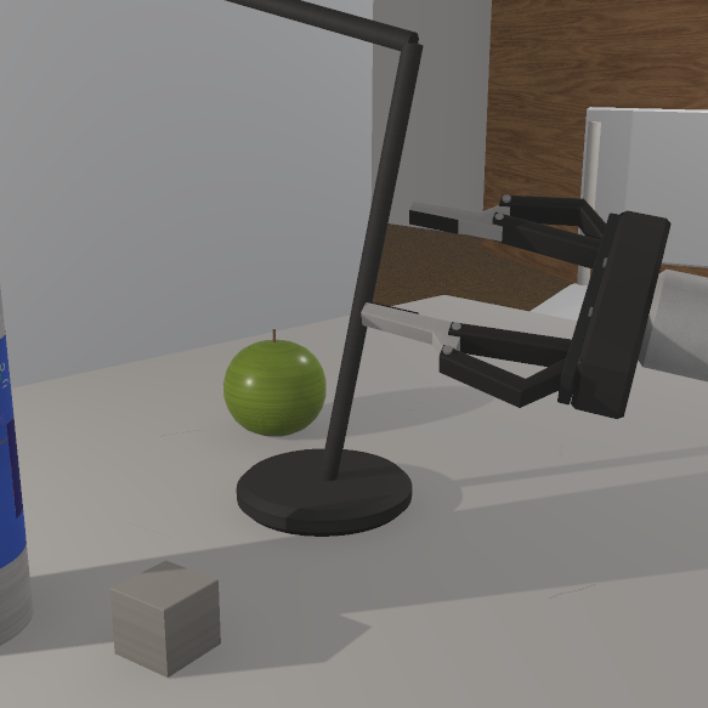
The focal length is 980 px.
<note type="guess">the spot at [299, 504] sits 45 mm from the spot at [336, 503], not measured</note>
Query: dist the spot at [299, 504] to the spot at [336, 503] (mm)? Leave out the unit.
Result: 23
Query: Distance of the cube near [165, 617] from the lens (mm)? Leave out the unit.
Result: 453
